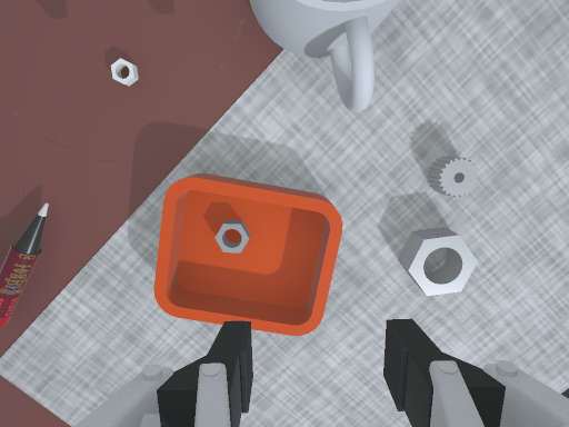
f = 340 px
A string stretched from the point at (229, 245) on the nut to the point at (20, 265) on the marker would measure 5.3 in.
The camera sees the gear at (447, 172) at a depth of 8 in.
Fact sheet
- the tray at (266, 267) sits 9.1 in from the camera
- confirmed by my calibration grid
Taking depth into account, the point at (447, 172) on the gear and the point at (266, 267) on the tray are 5.1 in apart.
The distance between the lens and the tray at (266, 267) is 9.1 in.
